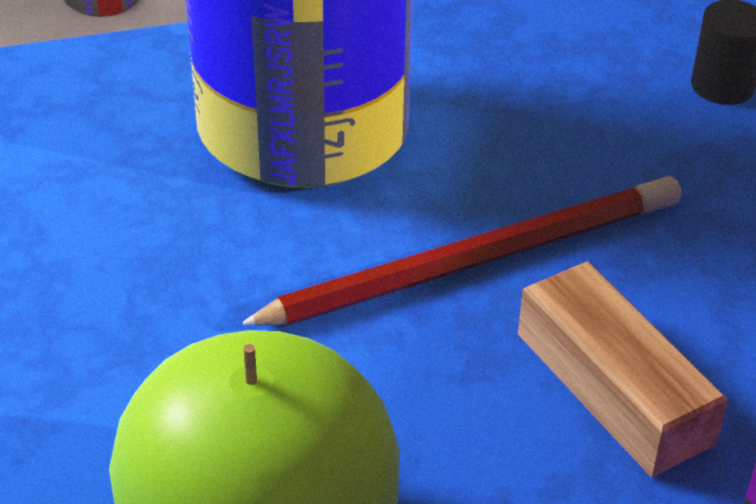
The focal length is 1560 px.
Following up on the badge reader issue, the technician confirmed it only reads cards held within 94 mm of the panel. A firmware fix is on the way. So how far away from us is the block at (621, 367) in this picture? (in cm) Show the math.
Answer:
Real span ≈ 6.4 cm
Opposite edges: (535, 283), (702, 450)
Span in pixels = √((702 − 535)² + (450 − 283)²) = 236 px
Depth = focal length × real span ÷ span in pixels = 1560 × 6.4 ÷ 236 = 42.3 cm
